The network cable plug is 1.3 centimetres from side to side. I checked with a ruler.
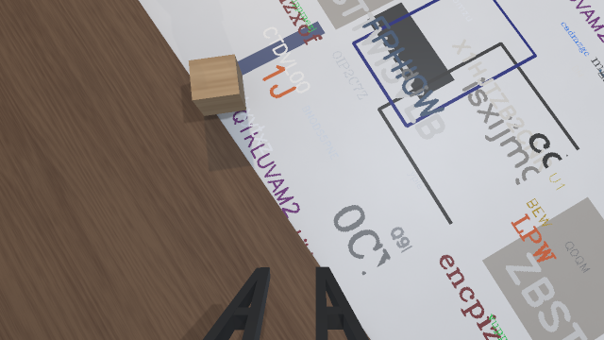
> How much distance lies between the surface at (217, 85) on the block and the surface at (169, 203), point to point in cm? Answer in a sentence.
That's roughly 6.9 centimetres.
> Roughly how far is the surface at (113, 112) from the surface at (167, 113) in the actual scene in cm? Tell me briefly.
Just about 3.1 centimetres.
